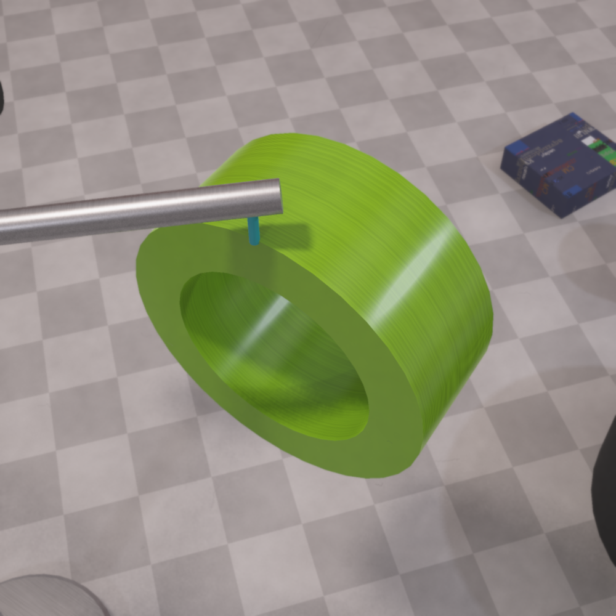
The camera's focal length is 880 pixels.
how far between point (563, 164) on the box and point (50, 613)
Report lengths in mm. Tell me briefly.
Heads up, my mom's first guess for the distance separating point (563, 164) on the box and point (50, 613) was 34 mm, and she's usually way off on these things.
545 mm

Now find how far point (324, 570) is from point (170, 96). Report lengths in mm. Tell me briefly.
Looks like 510 mm.

